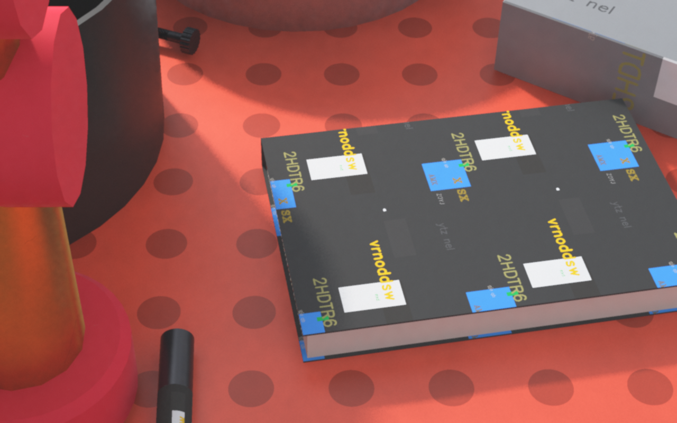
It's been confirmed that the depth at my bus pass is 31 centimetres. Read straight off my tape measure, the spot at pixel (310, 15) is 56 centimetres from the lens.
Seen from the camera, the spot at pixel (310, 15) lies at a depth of 56 centimetres.
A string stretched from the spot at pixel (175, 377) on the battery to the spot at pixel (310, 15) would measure 20 centimetres.
